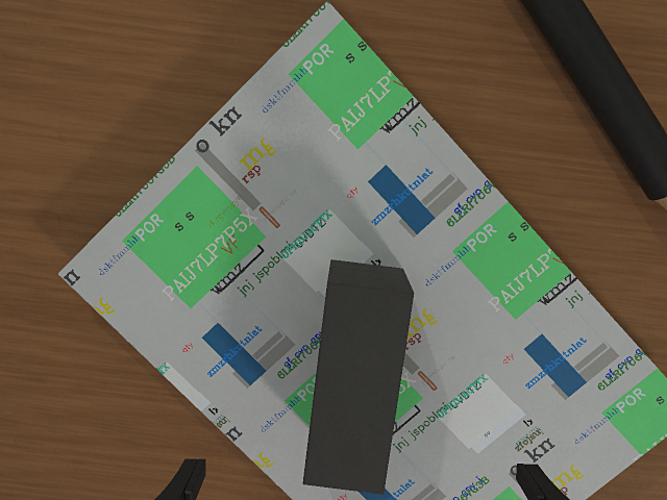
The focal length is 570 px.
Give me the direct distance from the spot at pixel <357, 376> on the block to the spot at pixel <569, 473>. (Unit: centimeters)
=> About 11.9 cm
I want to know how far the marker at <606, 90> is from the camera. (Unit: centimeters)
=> About 22.1 cm
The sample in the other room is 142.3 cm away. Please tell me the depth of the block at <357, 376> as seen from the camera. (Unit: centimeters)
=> About 19.9 cm
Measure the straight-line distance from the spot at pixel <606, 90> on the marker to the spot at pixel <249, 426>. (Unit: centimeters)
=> About 20.1 cm
